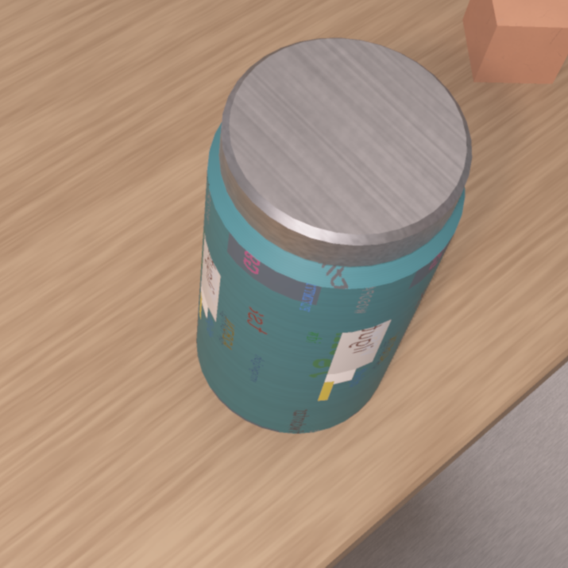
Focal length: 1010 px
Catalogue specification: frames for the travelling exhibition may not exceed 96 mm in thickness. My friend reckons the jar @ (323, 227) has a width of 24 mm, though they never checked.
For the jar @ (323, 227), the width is 67 mm.
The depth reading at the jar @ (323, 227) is 250 mm.
